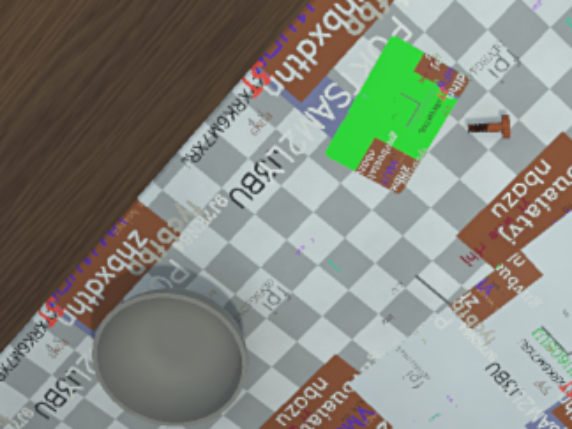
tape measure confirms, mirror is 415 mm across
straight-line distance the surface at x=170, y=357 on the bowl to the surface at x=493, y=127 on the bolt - 264 mm
